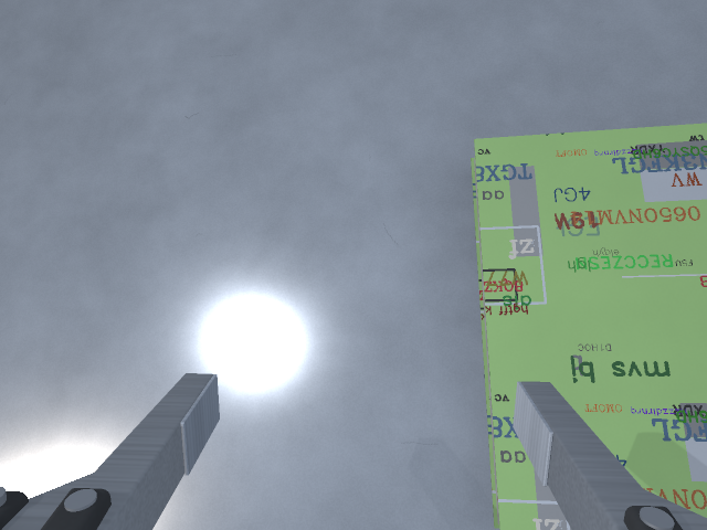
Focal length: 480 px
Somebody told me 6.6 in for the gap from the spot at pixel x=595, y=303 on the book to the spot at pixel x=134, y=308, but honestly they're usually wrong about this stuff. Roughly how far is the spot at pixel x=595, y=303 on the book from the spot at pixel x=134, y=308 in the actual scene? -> 8.9 in
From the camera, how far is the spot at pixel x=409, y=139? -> 10.2 in
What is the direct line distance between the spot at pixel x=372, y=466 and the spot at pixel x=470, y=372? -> 2.4 in
